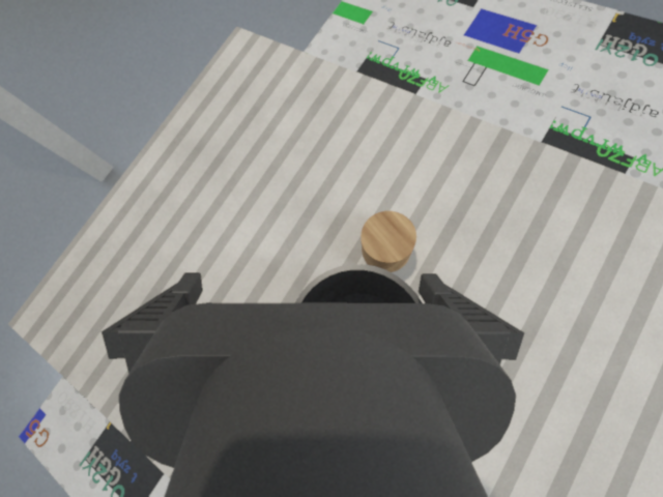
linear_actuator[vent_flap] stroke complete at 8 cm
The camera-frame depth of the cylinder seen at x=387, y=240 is 25 cm.
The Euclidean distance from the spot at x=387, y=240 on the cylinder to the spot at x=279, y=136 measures 15 cm.
